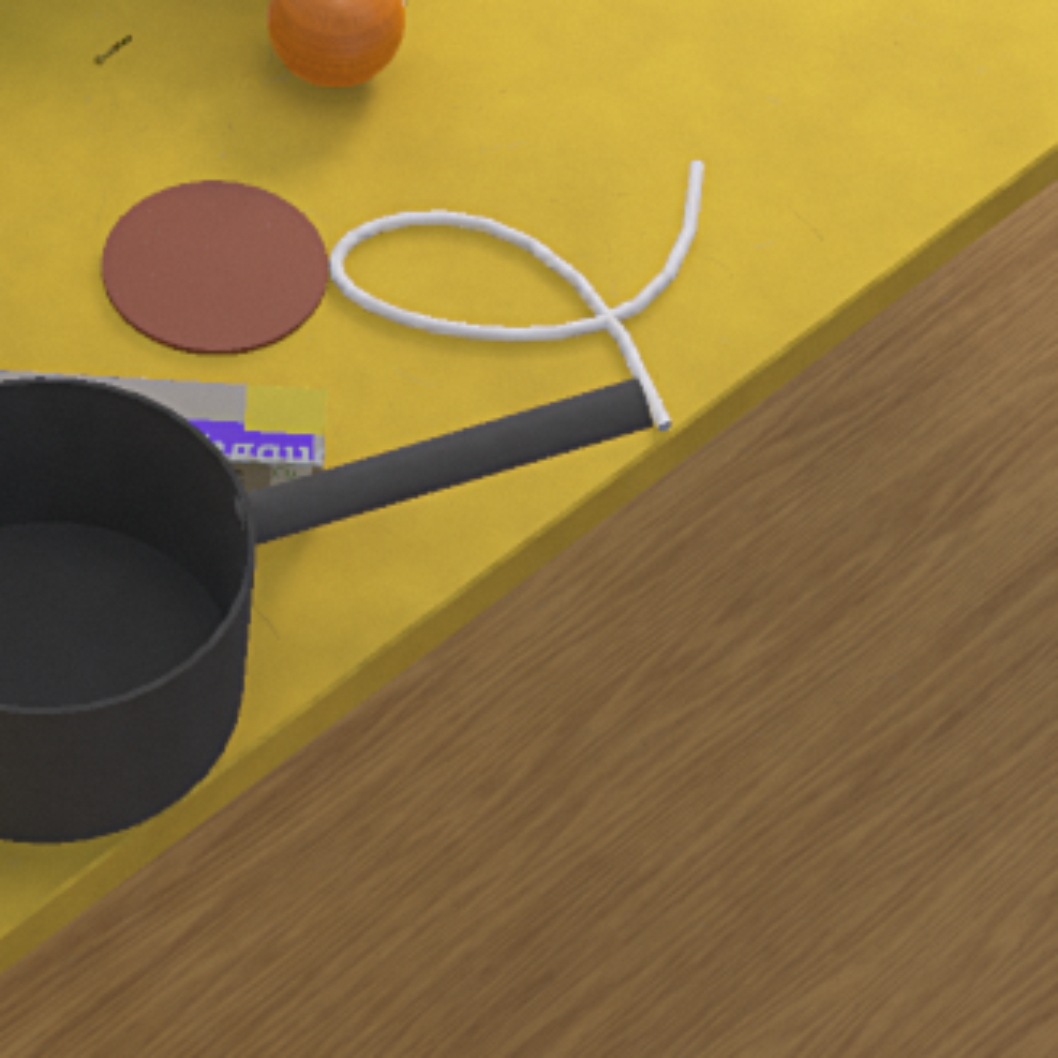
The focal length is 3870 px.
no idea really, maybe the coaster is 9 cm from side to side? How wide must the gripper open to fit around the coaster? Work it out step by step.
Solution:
Depth ≈ 176.8 cm
Edge pixels: (104, 268), (326, 268)
Apparent size = 326 - 104 = 222 px
True size = depth · apparent size / focal length = 176.8 · 222 / 3870 = 10.1 cm
